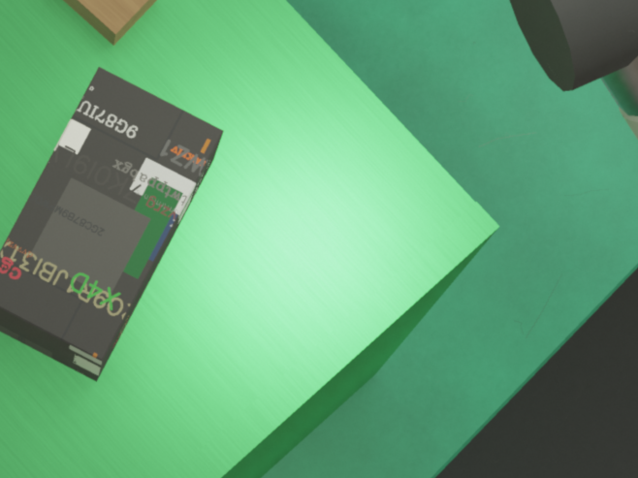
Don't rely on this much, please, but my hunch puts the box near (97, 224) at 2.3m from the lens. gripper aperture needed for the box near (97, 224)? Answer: 0.07m
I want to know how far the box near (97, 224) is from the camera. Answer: 1.66m
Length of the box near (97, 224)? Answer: 0.14m
